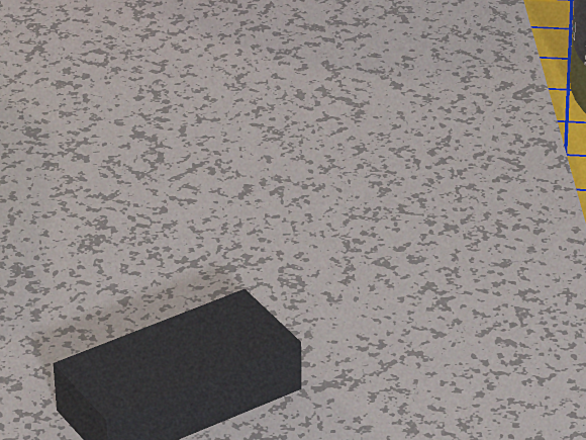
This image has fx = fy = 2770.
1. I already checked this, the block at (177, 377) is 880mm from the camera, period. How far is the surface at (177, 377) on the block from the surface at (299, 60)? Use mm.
Approx. 225mm
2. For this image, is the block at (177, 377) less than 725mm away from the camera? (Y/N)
N
